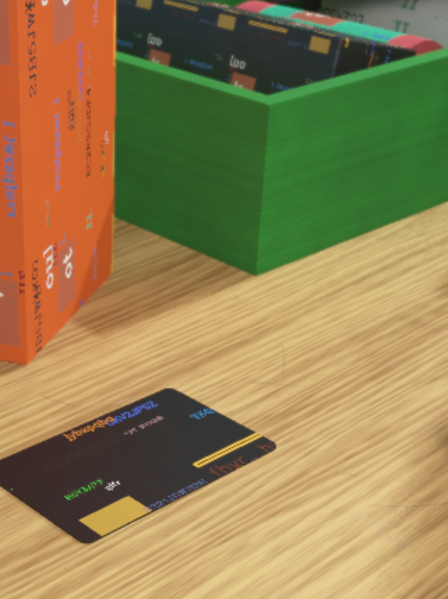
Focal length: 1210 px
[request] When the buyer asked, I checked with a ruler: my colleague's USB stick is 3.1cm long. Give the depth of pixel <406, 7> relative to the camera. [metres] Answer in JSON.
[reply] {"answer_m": 0.786}
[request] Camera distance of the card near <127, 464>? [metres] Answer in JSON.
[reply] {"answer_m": 0.393}
